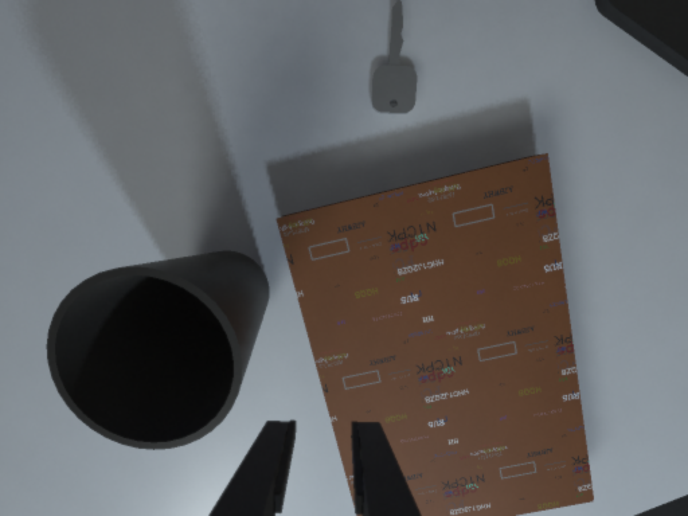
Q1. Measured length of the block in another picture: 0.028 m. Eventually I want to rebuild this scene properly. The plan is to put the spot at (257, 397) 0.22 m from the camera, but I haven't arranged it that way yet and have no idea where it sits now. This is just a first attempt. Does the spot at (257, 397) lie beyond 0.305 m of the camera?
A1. No

